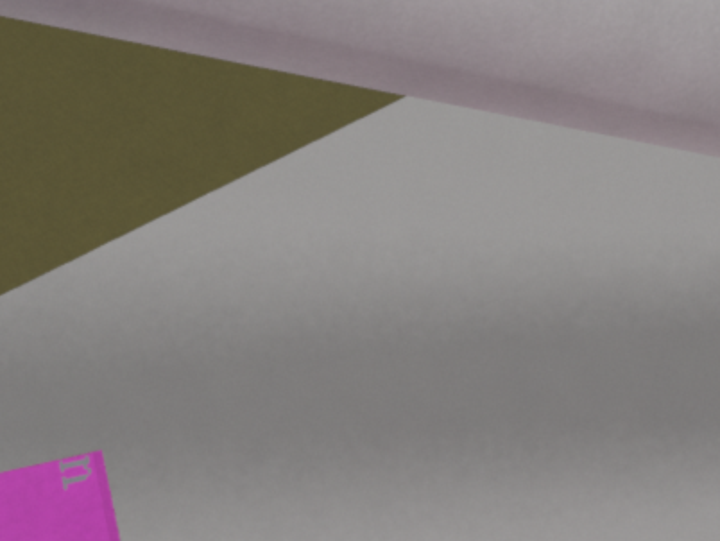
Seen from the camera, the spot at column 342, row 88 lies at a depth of 184 centimeters.
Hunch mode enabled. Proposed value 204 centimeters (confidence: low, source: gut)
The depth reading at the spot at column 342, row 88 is 184 centimeters.
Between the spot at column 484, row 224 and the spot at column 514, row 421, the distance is 8 centimeters.
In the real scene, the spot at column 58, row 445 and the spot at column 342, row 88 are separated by 134 centimeters, point to point.
